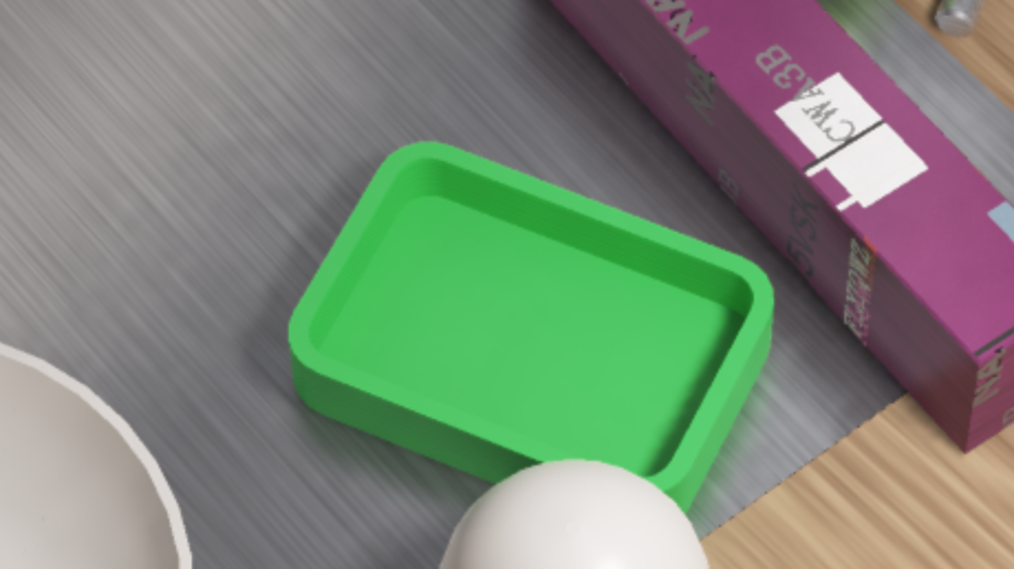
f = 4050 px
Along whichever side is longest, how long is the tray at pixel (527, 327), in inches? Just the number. 4.5
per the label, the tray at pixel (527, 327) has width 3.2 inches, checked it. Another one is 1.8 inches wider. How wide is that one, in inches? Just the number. 5
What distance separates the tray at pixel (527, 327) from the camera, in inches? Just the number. 42.2
